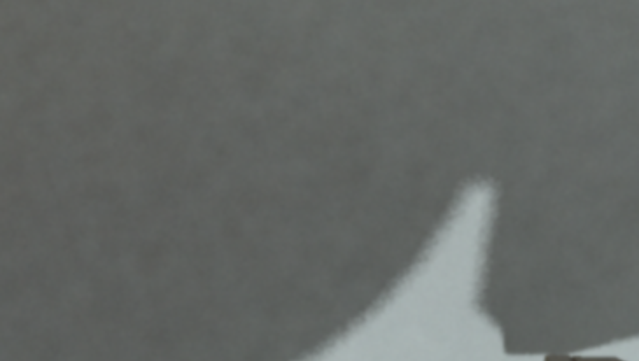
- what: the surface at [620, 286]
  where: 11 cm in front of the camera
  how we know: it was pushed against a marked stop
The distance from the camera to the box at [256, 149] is 10 cm.
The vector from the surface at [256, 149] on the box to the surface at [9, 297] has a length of 3 cm.
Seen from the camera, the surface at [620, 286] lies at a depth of 11 cm.
